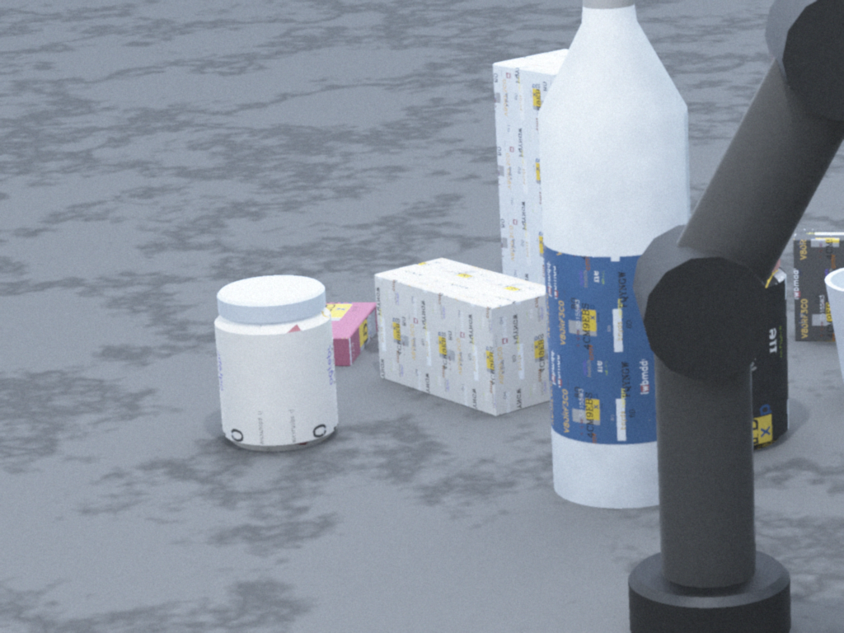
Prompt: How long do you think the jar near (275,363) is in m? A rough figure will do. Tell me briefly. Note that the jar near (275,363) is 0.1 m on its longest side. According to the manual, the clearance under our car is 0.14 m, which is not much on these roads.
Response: The answer is 0.1 m.

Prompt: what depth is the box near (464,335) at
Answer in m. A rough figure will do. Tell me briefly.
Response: The camera is 1.6 m from the box near (464,335).

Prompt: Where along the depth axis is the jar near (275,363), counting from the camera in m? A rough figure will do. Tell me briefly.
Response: The depth is 1.5 m.

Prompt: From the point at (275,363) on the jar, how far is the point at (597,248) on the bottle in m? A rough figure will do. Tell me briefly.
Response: I get 0.2 m.

